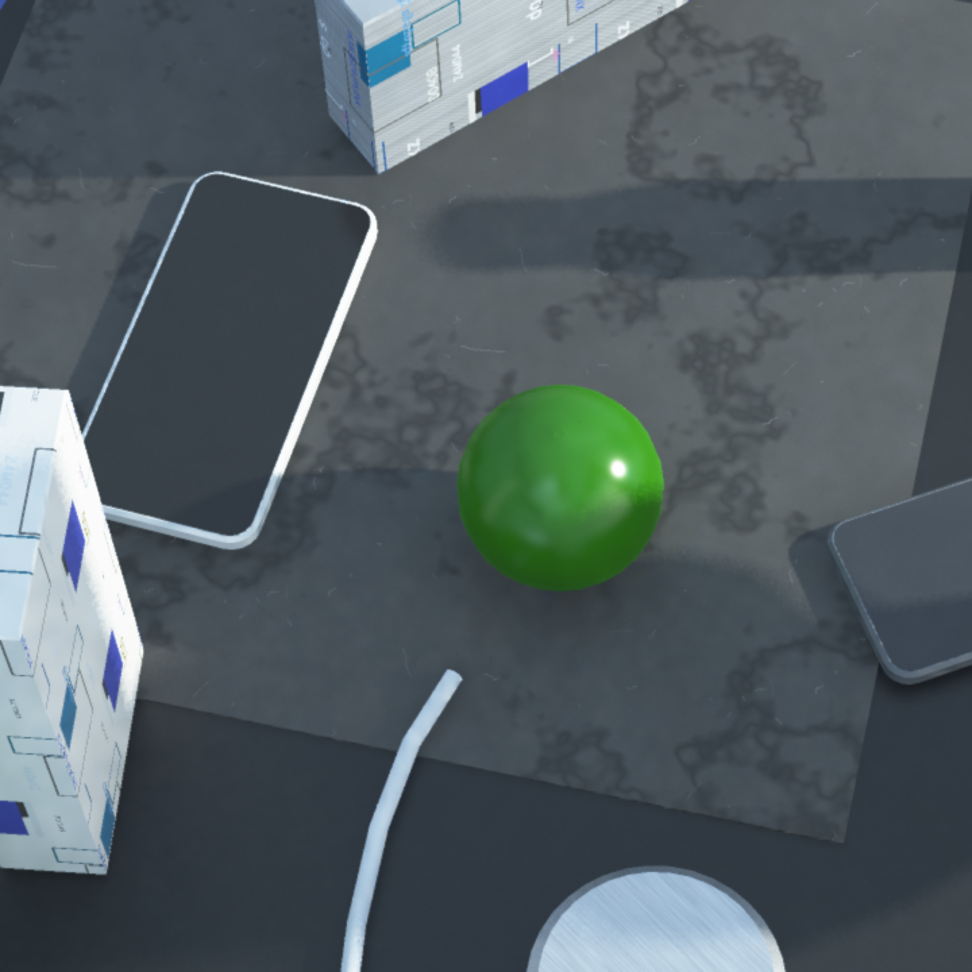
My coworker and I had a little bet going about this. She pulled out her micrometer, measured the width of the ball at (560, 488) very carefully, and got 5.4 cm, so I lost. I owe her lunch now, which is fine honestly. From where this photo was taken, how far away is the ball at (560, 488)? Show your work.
True span ≈ 5.4 cm, as given
Opposite edges: (469, 442), (651, 534)
Span in the image = sqrt((651 - 469)^2 + (534 - 442)^2) = 204 px
Focal length ≈ 2920 px
Depth = focal length * true span / span in the image = 2920 * 5.4 / 204 = 77.3 cm
